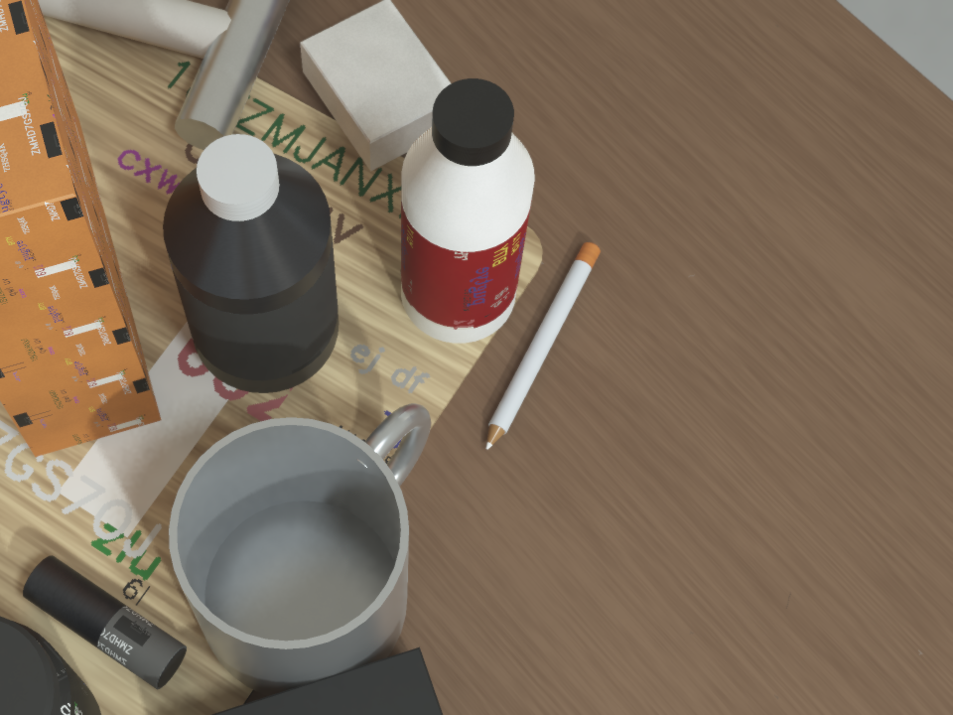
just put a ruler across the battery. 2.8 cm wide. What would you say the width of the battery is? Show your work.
True size: about 2.8 cm (given)
Answer: 2.8 cm
